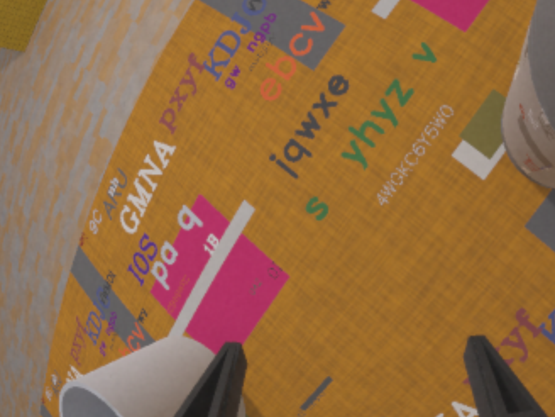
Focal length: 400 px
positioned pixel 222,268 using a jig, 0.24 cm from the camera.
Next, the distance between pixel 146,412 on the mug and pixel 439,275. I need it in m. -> 0.162m
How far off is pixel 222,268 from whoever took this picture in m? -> It looks closer to 0.237m, so I'd double-check that 0.24 cm.
